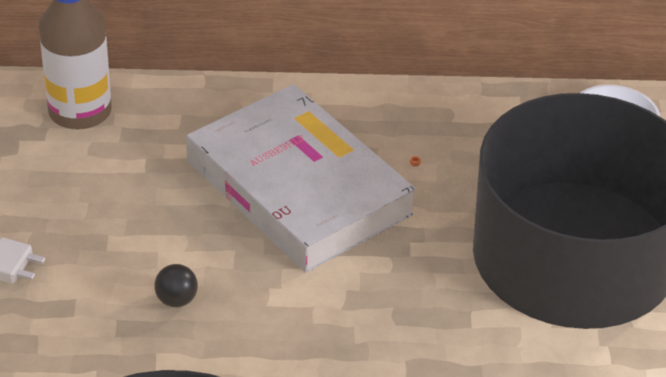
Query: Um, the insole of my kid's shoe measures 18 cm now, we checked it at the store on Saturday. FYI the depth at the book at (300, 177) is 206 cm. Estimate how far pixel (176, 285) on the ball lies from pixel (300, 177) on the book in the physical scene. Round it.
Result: 22 cm
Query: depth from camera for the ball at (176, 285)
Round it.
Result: 193 cm
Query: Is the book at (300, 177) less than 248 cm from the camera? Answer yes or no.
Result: yes
